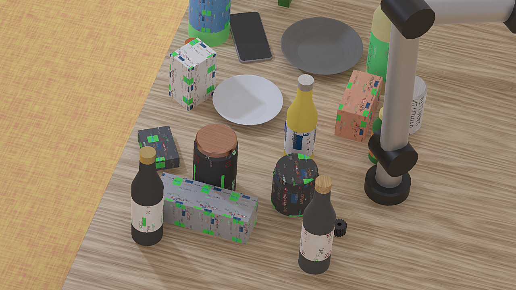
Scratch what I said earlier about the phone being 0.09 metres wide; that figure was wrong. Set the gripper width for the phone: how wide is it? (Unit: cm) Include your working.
Depth ~ 361.5 cm
Edges: (234, 42), (265, 33)
Span in the image = sqrt((265 - 234)**2 + (42 - 33)**2) = 32 px
Focal length ~ 1700 px
Actual span = depth * span in the image / focal length = 361.5 * 32 / 1700 = 6.8 cm
